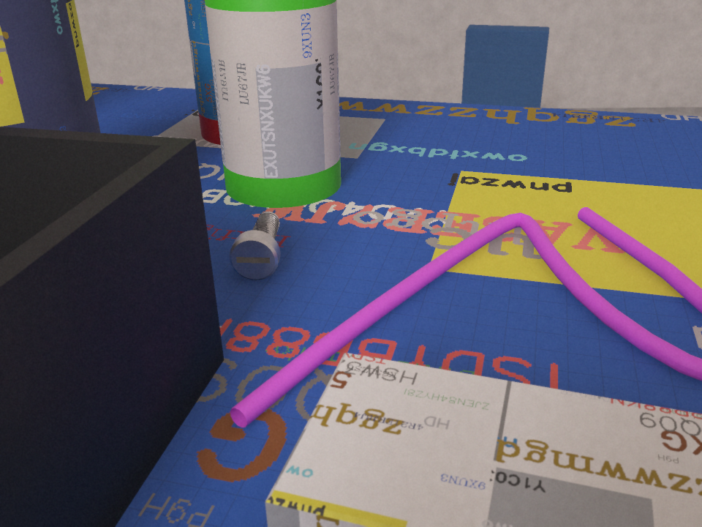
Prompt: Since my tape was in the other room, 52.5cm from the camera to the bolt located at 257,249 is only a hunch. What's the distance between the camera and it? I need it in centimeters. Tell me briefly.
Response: Estimated at 26.3cm.

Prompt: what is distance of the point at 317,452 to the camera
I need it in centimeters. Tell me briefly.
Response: Roughly 13.8cm from the viewpoint.

